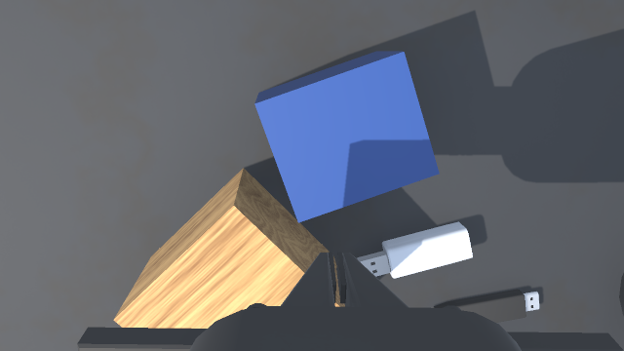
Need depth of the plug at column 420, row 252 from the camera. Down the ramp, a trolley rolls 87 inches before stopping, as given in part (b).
8.4 inches
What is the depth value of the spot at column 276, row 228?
7.2 inches
